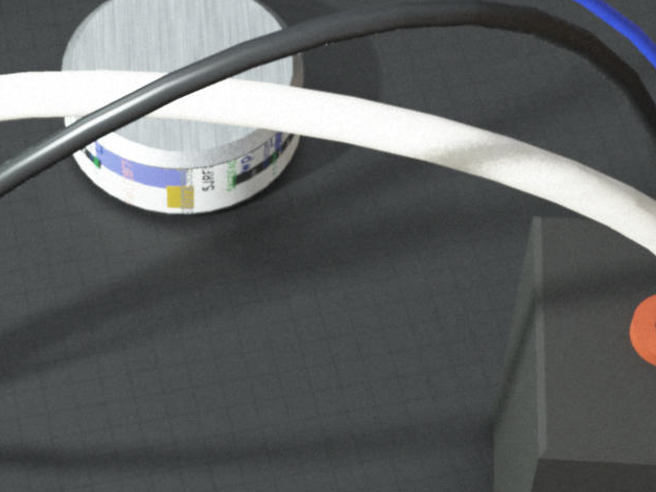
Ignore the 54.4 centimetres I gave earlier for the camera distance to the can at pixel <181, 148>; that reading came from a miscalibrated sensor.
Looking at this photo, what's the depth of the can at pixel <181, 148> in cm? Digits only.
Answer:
72.6
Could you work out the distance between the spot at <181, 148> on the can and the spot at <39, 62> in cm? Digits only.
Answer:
9.3
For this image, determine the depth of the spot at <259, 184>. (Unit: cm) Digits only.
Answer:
75.2
